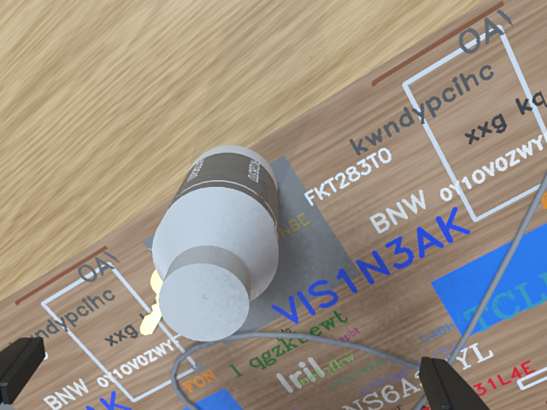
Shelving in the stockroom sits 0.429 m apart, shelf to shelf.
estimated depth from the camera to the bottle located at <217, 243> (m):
0.17
